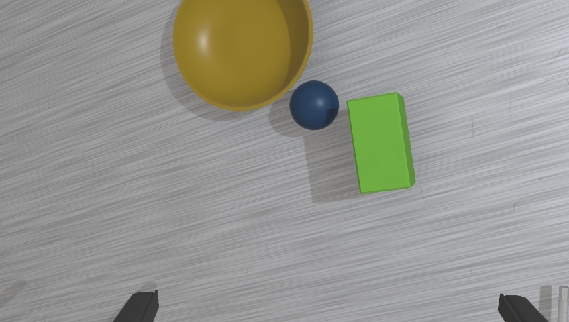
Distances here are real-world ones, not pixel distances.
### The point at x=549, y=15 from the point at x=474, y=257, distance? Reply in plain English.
Straight line: 18.9 centimetres.

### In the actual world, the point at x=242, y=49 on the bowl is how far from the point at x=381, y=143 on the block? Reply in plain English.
About 15.8 centimetres, straight-line.

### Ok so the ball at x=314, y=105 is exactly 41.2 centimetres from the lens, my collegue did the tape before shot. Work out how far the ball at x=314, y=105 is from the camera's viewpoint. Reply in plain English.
It's 41.2 centimetres away.

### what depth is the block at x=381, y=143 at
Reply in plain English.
38.2 centimetres from the camera.

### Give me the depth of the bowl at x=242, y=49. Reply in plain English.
The depth is 46.4 centimetres.

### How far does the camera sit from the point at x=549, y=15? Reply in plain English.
It's 39.7 centimetres away.

